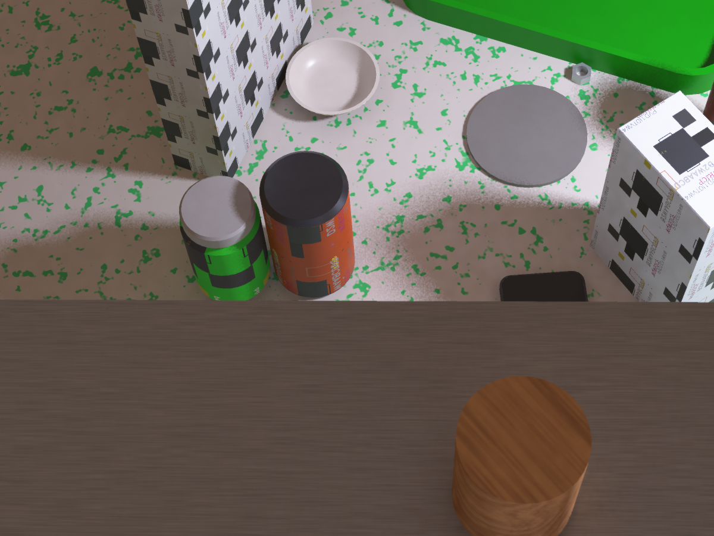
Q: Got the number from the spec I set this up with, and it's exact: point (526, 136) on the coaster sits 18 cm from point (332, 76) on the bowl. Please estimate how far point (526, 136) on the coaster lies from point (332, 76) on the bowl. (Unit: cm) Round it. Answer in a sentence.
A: A straight line from point (526, 136) on the coaster to point (332, 76) on the bowl would be 18 cm long.
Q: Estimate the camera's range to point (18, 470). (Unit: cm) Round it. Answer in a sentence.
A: Relative to the camera, point (18, 470) sits at a depth of 51 cm.
